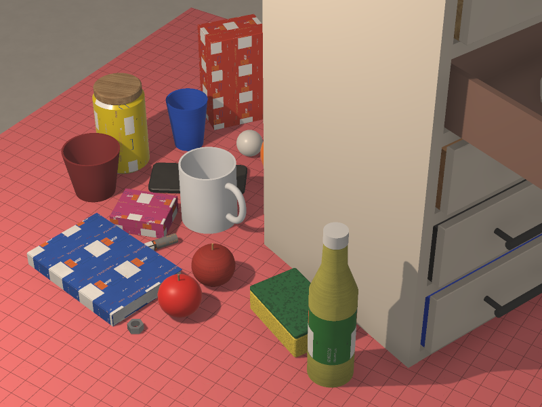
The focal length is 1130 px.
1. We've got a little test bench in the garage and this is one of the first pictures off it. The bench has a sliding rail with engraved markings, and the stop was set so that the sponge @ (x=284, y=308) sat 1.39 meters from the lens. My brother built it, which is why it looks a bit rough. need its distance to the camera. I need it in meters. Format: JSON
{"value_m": 1.39}
